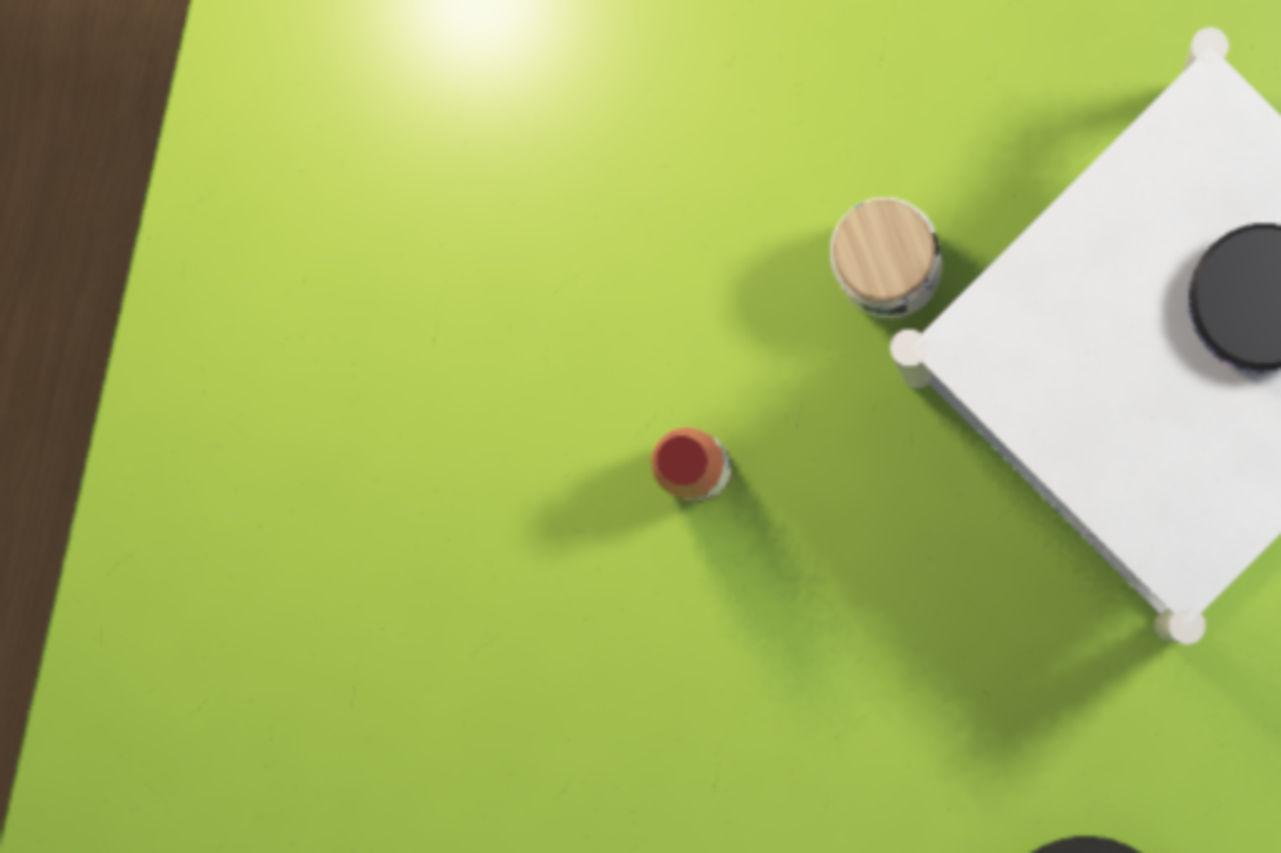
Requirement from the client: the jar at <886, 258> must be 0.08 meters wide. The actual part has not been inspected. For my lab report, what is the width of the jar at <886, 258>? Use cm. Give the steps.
Depth ≈ 249.1 cm
Edges: (831, 257), (939, 257)
Span in the image = 939 - 831 = 108 px
Focal length ≈ 4100 px
Actual span = depth × span in the image / focal length = 249.1 × 108 / 4100 = 6.6 cm
